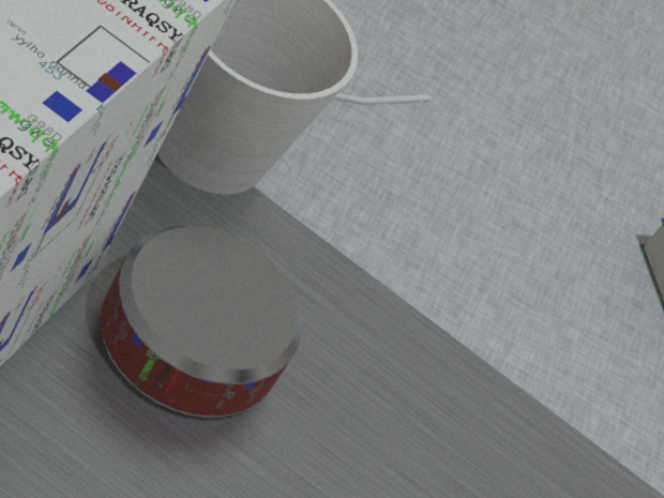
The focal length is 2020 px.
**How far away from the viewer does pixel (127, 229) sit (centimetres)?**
93.5 centimetres

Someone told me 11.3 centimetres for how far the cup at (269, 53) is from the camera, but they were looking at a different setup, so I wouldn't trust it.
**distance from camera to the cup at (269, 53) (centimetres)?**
98.2 centimetres

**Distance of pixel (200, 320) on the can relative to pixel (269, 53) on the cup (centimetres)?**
16.9 centimetres

